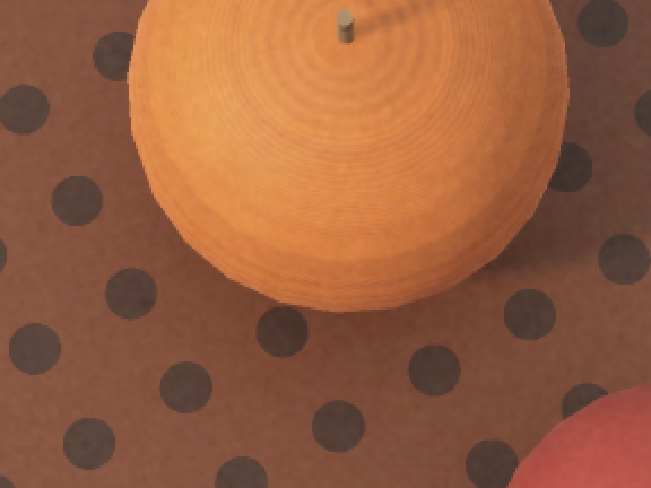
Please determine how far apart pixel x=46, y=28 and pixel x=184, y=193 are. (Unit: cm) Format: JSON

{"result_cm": 6.6}

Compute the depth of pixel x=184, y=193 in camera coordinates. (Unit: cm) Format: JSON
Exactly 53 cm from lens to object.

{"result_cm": 53}

